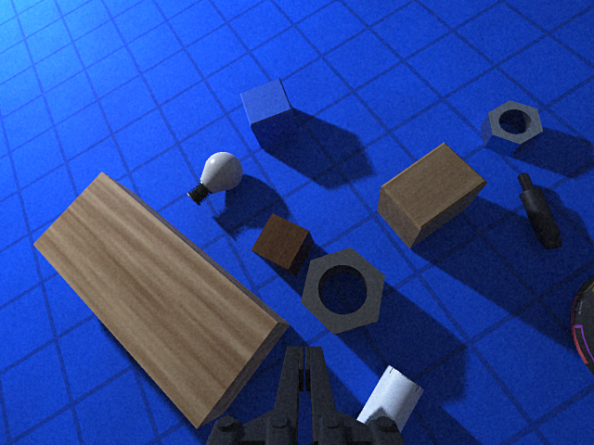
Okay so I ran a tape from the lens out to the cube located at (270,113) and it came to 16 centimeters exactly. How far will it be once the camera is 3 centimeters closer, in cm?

13 centimeters

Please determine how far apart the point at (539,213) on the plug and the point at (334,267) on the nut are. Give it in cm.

Around 9 centimeters

